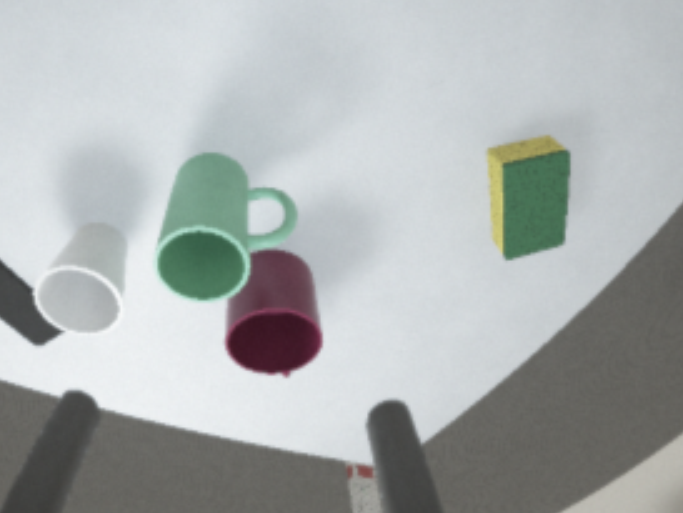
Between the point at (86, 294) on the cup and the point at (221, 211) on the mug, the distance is 189 mm.
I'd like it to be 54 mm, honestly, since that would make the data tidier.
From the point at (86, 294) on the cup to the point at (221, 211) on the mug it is 189 mm.
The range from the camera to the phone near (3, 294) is 386 mm.
